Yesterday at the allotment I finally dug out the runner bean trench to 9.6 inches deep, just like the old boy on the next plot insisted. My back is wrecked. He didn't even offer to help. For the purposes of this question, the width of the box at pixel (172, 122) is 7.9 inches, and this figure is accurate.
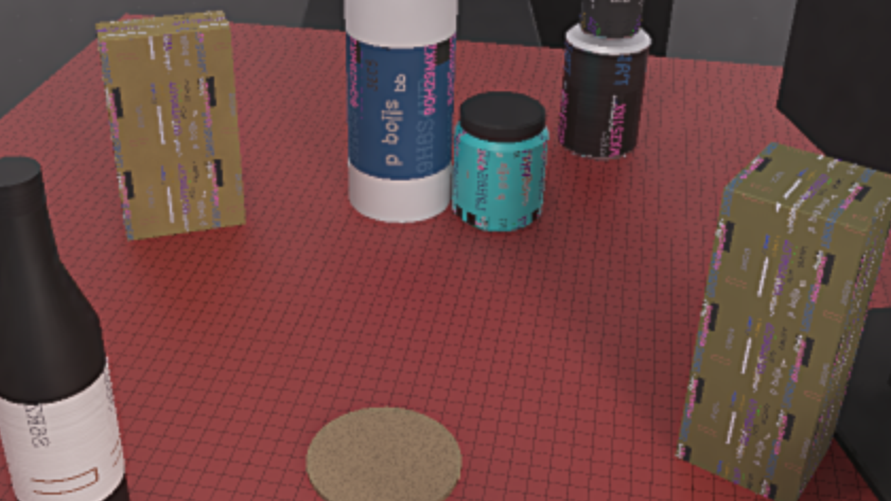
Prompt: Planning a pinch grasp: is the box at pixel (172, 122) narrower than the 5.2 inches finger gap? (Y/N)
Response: N

